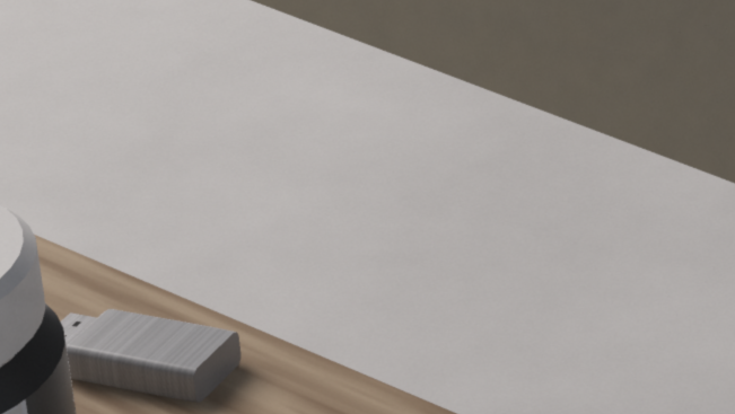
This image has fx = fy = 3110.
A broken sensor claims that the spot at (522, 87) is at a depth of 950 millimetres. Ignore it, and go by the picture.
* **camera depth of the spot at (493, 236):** 720 millimetres
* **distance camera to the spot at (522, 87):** 1155 millimetres
